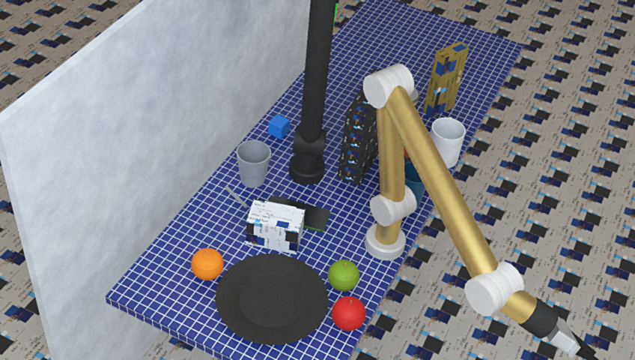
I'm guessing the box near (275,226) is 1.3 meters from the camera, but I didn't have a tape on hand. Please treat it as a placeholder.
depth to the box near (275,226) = 1.78 meters
